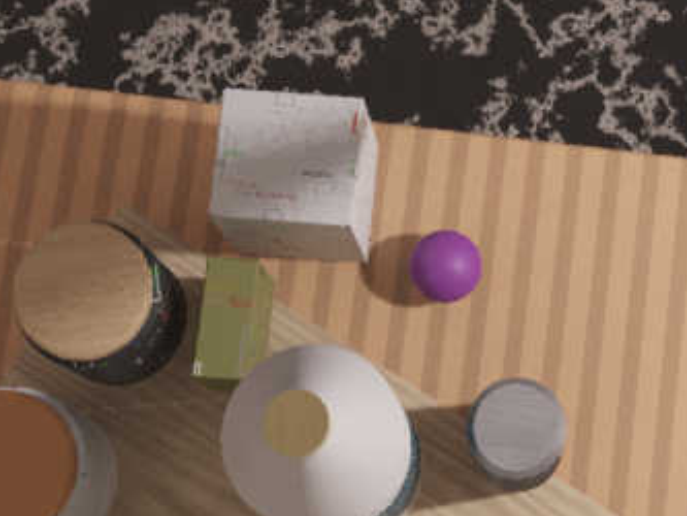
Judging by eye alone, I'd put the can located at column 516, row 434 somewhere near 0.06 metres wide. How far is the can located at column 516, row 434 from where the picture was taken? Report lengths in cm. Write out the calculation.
Real size ~ 5.1 cm
Edge pixels: (467, 434), (564, 434)
Size in pixels = 564 - 467 = 97 px
Focal length ~ 2230 px
Distance from the camera = focal length * real size / size in pixels = 2230 * 5.1 / 97 = 117.2 cm
